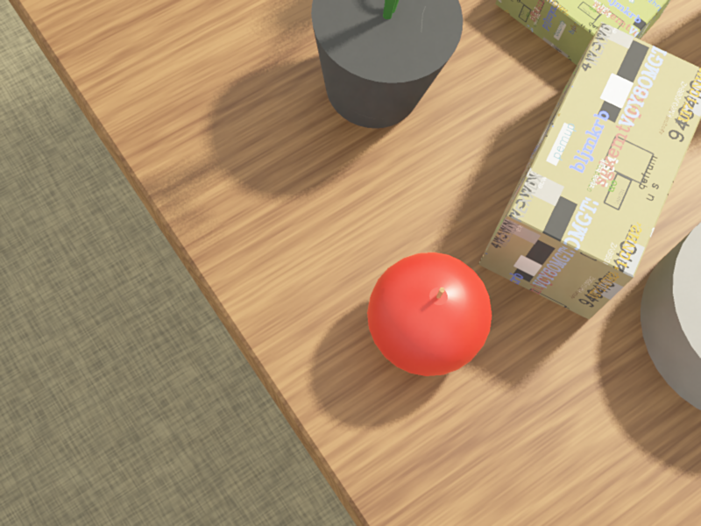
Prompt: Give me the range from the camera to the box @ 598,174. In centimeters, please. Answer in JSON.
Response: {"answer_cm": 51.7}

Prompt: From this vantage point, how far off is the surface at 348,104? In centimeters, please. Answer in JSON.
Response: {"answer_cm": 57.2}

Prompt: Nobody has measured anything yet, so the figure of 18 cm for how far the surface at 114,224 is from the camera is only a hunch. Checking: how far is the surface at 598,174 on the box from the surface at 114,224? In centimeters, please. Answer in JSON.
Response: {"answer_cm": 84.6}

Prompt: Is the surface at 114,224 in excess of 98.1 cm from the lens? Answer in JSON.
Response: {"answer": true}

